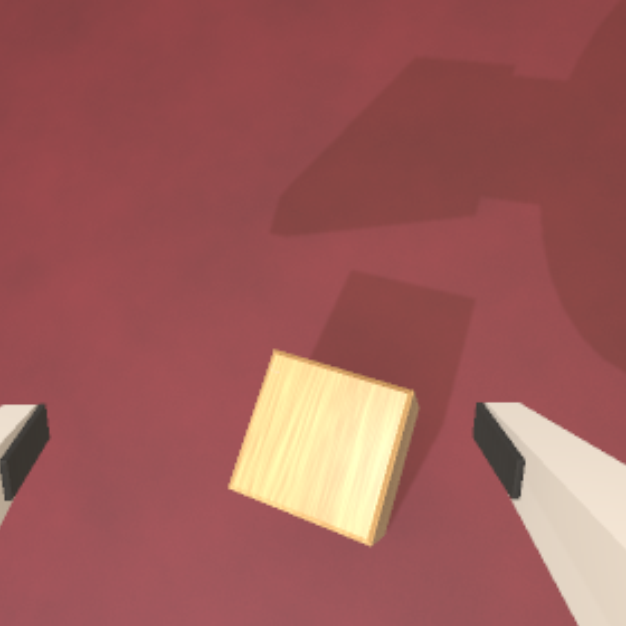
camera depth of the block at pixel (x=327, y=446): 162 mm
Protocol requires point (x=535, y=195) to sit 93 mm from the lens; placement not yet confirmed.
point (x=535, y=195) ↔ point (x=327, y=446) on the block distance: 116 mm
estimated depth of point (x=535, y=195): 212 mm
